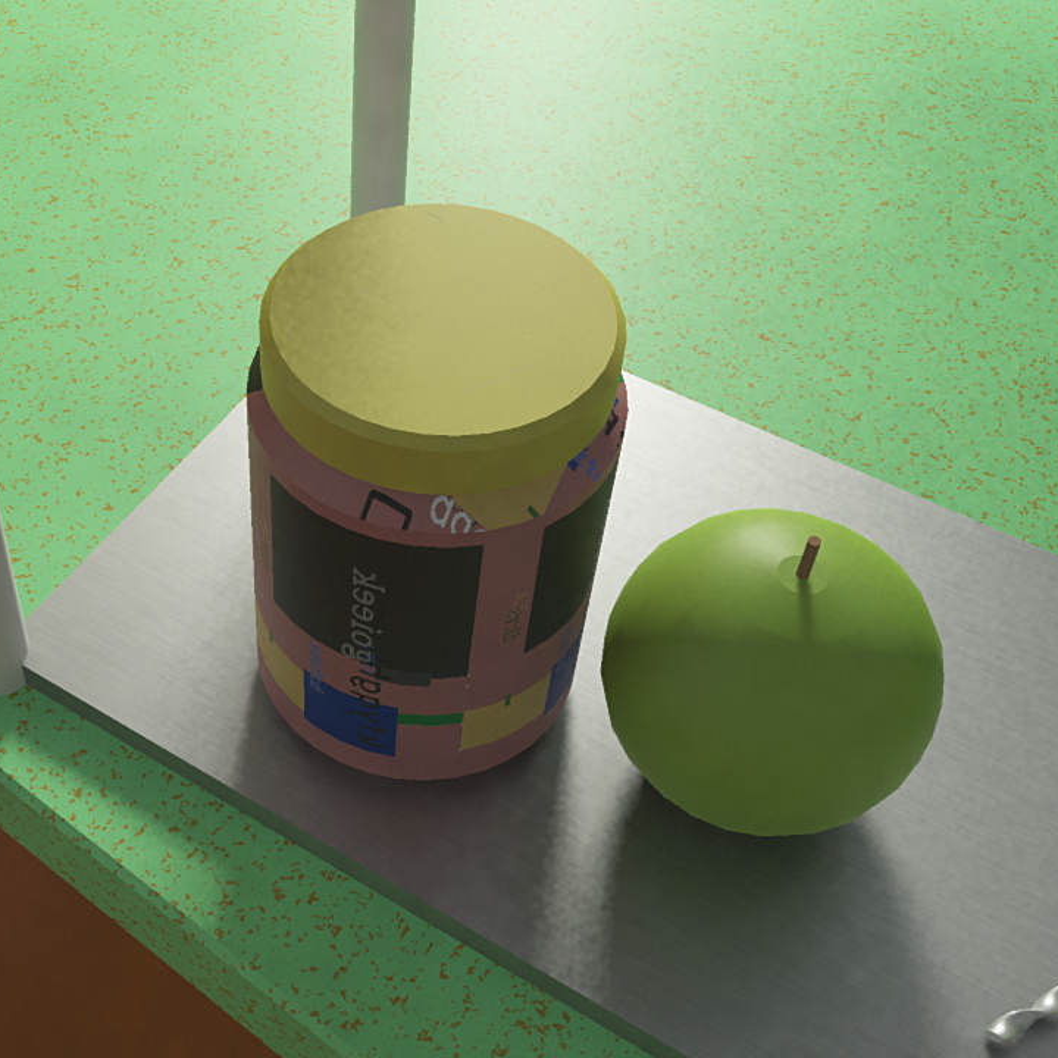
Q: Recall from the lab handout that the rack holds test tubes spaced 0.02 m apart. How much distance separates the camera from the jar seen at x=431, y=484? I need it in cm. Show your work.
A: Actual span ≈ 6.9 cm
Edges: (249, 457), (604, 524)
Span in the image = sqrt((604 - 249)^2 + (524 - 457)^2) = 361 px
Focal length ≈ 1610 px
Depth = focal length * actual span / span in the image = 1610 * 6.9 / 361 = 30.8 cm
